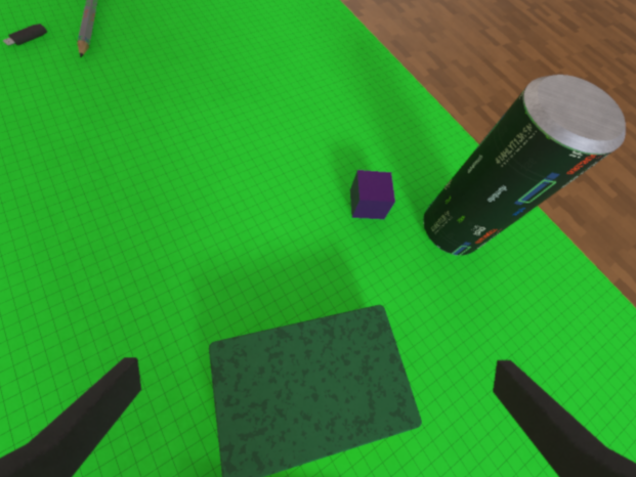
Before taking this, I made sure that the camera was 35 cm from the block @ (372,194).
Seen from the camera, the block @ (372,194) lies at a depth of 35 cm.
